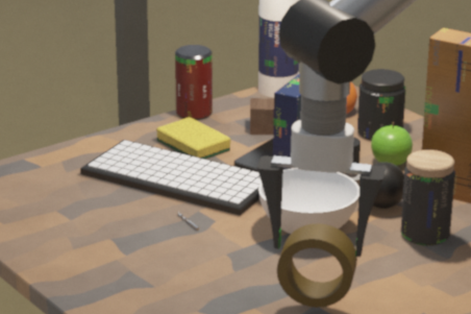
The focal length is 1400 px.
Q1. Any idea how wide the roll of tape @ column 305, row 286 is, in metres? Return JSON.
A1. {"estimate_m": 0.1}

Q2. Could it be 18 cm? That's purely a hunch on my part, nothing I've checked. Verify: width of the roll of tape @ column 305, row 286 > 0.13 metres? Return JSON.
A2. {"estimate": false}

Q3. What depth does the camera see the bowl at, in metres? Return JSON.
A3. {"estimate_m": 2.2}

